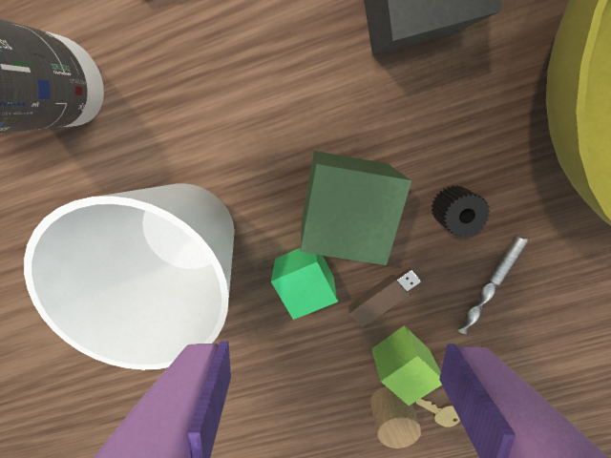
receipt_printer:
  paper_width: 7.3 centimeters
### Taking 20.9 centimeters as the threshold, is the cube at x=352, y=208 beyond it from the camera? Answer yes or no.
no

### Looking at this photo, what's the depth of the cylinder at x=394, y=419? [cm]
about 23.7 centimeters

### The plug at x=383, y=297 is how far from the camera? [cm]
about 22.2 centimeters

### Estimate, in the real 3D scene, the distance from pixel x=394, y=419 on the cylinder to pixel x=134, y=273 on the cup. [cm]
about 20.9 centimeters

